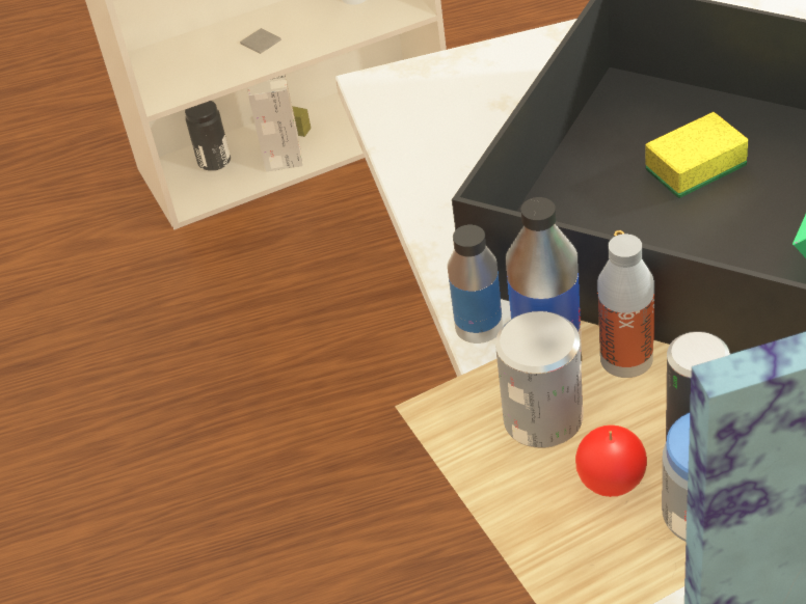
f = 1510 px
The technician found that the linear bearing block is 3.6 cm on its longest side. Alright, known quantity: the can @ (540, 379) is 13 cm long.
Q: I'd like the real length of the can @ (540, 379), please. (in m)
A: 0.13 m
